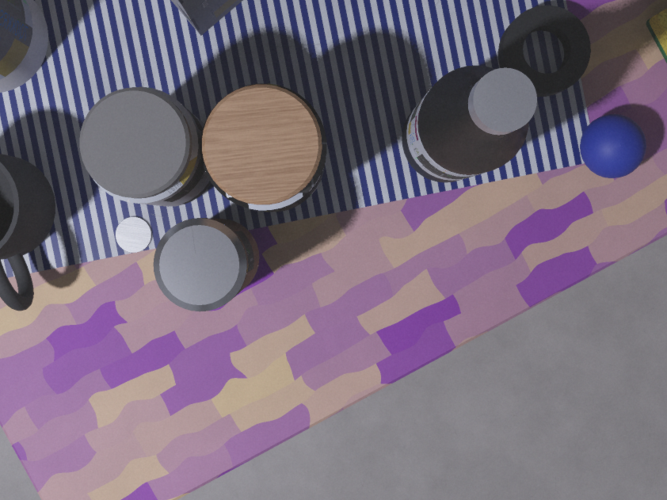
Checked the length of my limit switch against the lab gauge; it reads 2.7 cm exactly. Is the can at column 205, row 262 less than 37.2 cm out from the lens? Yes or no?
no
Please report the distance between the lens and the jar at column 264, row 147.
58.8 cm from the camera.
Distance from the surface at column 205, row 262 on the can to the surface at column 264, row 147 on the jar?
I'd say 7.2 cm.
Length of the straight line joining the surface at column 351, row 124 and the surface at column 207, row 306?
About 19.5 cm.
